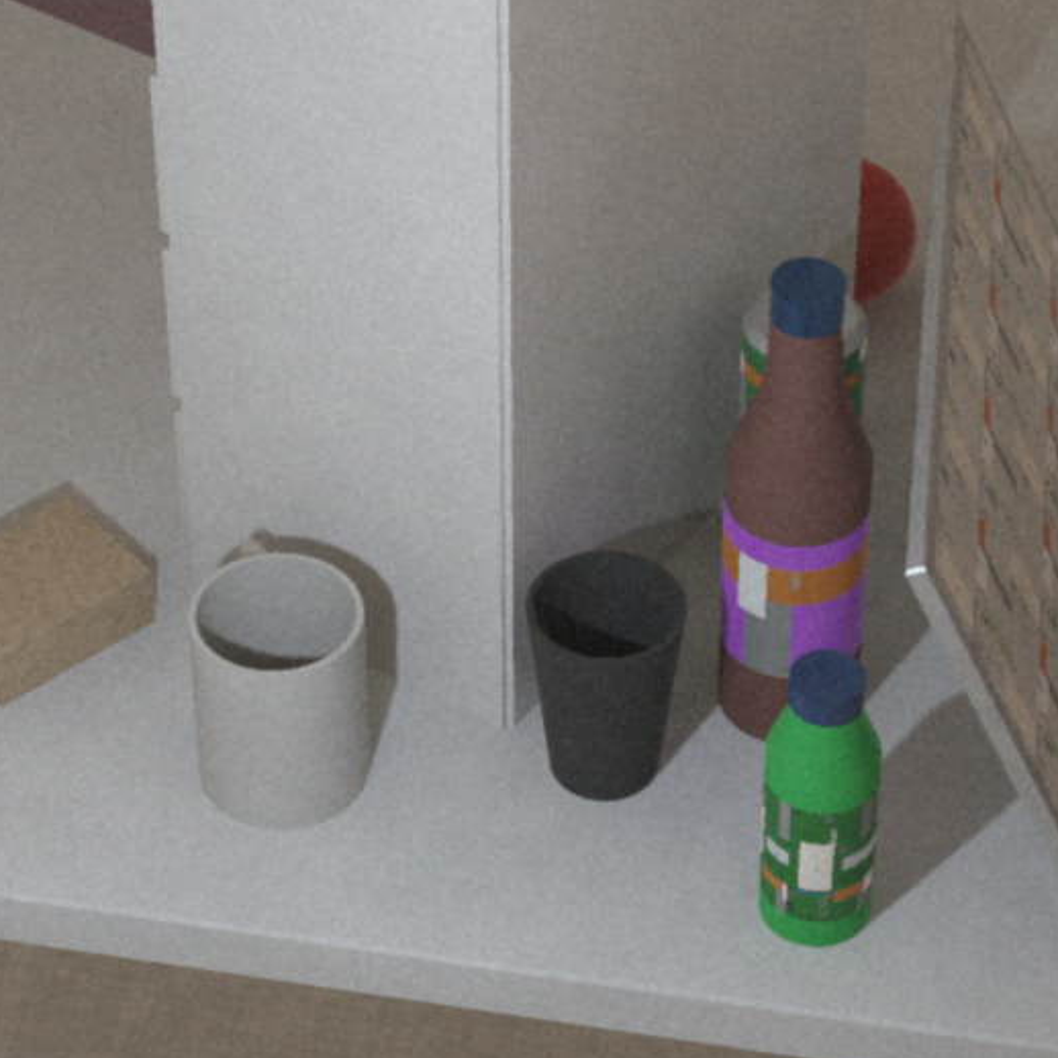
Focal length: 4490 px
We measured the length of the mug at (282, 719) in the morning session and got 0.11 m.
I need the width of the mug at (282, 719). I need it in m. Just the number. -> 0.07
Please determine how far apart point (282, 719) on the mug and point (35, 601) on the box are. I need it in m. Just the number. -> 0.15
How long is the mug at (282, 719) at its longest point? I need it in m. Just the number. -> 0.11
